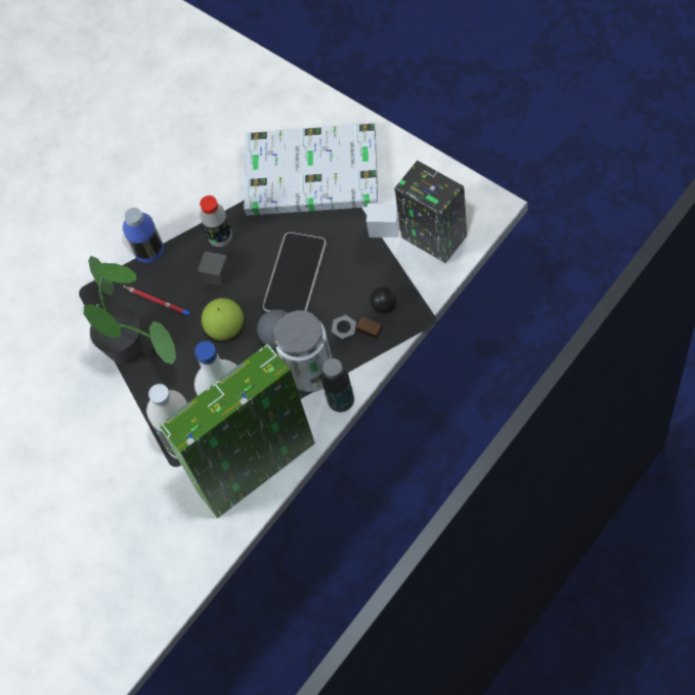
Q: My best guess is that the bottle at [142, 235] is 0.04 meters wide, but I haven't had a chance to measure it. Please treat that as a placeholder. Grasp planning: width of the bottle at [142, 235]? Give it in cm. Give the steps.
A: Depth ≈ 249.0 cm
Edges: (127, 241), (156, 228)
Apparent size = sqrt((156 - 127)^2 + (241 - 228)^2) = 32 px
Focal length ≈ 1460 px
Real size = depth * apparent size / focal length = 249.0 * 32 / 1460 = 5.5 cm
